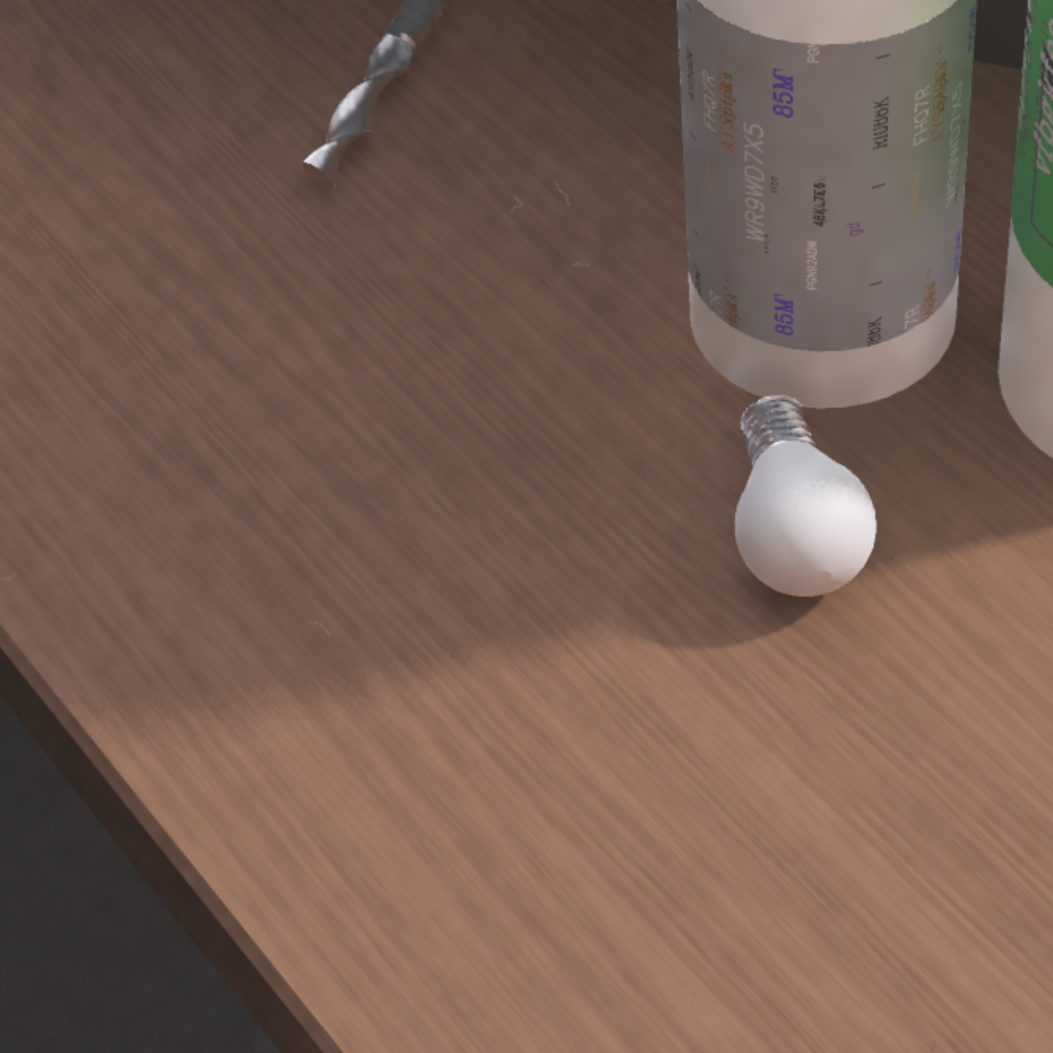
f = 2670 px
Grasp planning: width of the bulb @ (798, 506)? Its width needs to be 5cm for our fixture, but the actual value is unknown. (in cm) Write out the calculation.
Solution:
Depth ~ 45.5 cm
Opposite edges: (743, 492), (870, 501)
Size in the image = sqrt((870 - 743)**2 + (501 - 492)**2) = 127 px
True size = depth * size in the image / focal length = 45.5 * 127 / 2670 = 2.2 cm
